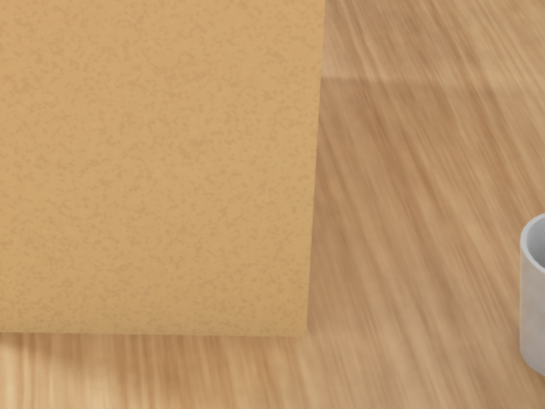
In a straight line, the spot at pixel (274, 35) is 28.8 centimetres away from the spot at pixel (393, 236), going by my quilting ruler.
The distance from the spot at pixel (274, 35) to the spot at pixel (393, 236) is 28.8 centimetres.
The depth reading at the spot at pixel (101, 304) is 89.7 centimetres.
